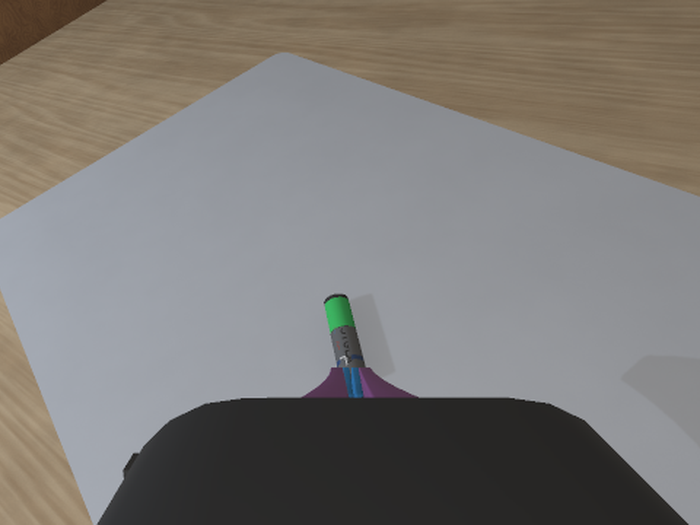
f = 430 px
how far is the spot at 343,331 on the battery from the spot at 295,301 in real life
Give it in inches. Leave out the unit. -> 1.9
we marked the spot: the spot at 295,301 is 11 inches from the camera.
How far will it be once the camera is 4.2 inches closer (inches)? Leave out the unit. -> 6.8
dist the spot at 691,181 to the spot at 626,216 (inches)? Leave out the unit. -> 2.1
